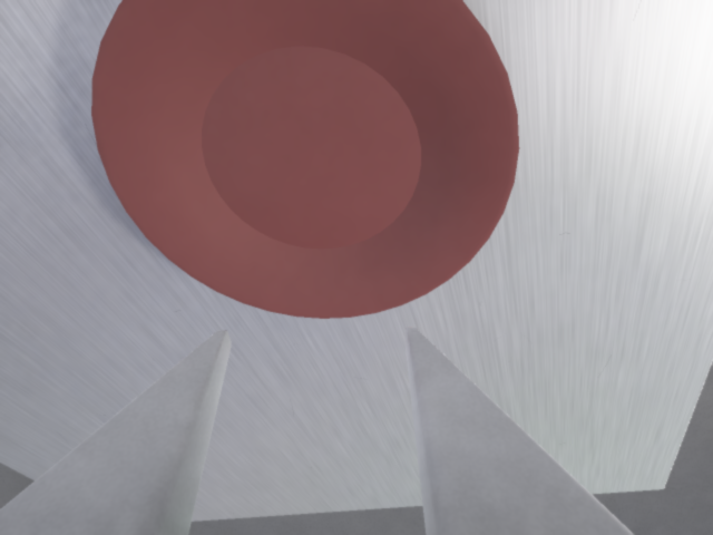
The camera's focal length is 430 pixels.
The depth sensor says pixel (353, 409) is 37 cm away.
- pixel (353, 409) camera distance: 37 cm.
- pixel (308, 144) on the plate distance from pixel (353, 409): 25 cm.
